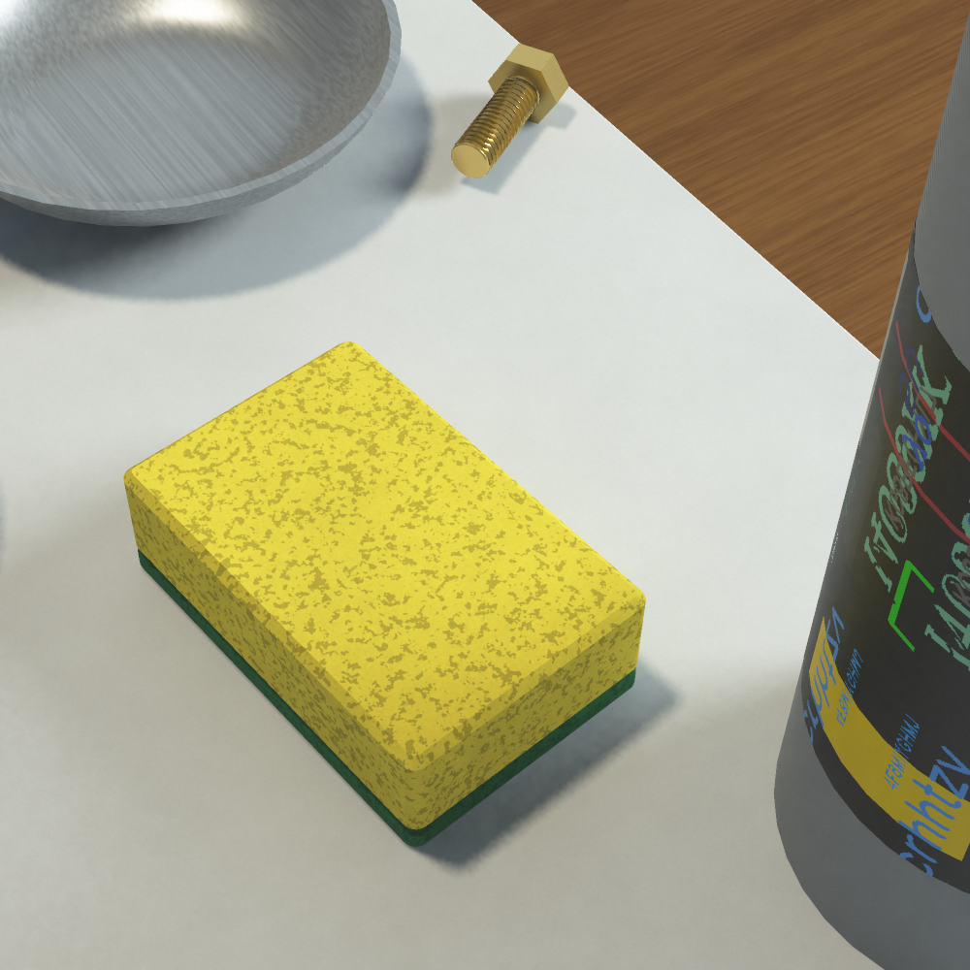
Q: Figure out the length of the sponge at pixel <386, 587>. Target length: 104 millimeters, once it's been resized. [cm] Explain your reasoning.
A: Depth ≈ 41.5 cm
Edge pixels: (229, 409), (552, 747)
Apparent size = √((552 − 229)² + (747 − 409)²) = 468 px
Focal length ≈ 1900 px
Physical size = depth × apparent size ÷ focal length = 41.5 × 468 ÷ 1900 = 10.2 cm
